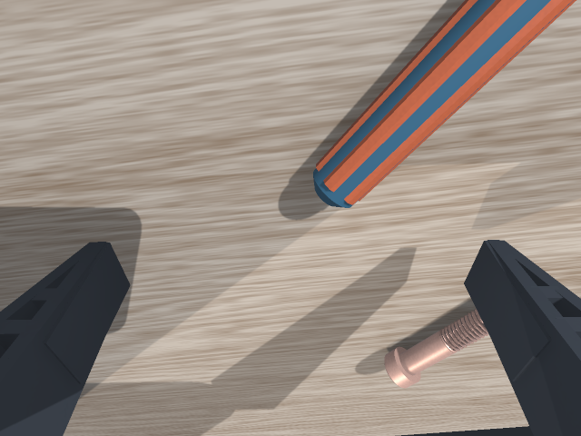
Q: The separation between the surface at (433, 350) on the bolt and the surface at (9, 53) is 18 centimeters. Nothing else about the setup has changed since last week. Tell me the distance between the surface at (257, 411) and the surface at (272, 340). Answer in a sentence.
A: It comes to 8.3 centimeters.
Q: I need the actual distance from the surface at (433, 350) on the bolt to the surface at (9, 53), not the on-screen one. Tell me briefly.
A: 18 centimeters
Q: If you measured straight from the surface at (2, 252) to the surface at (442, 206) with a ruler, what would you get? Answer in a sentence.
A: It comes to 16 centimeters.
